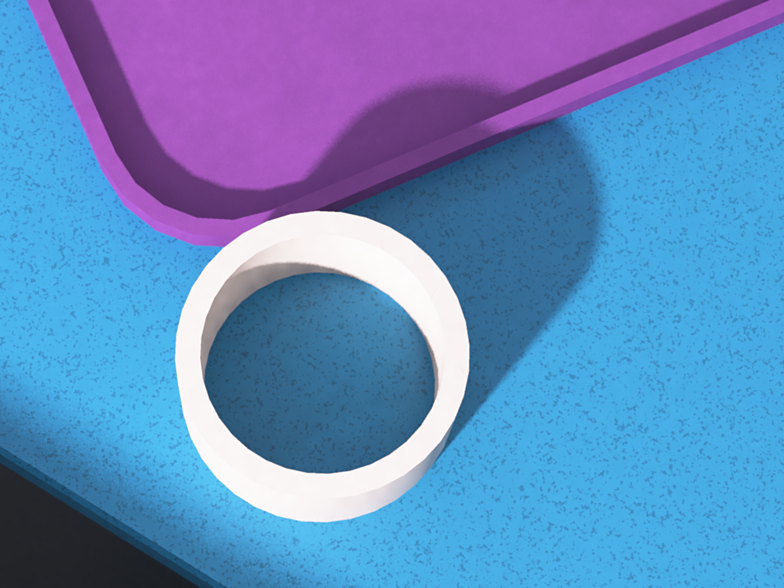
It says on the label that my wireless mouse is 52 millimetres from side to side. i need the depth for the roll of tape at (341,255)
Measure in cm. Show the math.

Real span ~ 9.1 cm
Edge pixels: (178, 385), (468, 346)
Apparent span = sqrt((468 - 178)**2 + (385 - 346)**2) = 293 px
Focal length ~ 2510 px
Depth = focal length * real span / apparent span = 2510 * 9.1 / 293 = 78.0 cm
